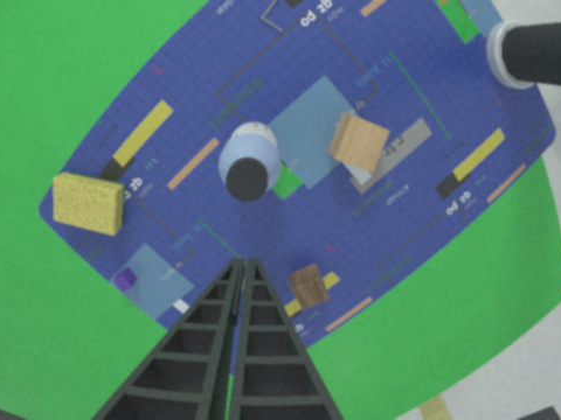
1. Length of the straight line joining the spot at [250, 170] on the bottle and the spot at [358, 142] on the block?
149 mm
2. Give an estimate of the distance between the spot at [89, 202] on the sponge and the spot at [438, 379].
654 mm
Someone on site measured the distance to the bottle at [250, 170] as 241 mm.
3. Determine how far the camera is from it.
241 mm
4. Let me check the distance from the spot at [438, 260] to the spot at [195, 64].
424 mm
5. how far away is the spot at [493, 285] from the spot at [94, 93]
665 mm
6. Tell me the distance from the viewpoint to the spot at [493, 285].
487 mm
